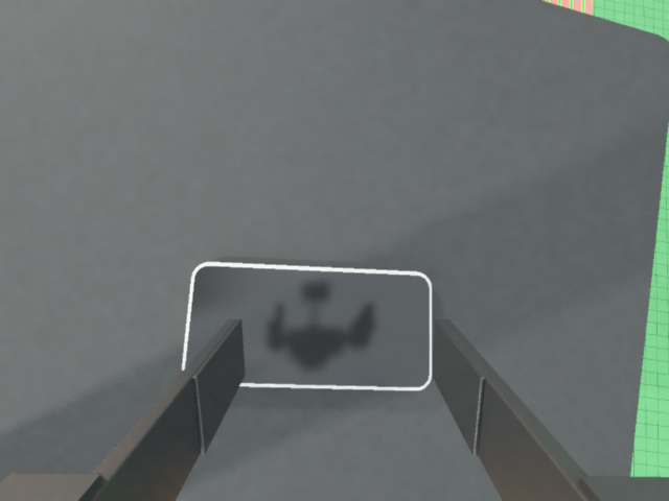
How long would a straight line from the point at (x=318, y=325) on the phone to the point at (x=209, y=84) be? 0.173 metres
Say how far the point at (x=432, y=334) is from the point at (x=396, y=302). 0.033 metres
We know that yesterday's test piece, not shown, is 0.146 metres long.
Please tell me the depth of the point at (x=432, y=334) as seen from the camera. 0.185 metres
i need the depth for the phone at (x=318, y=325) 0.174 metres
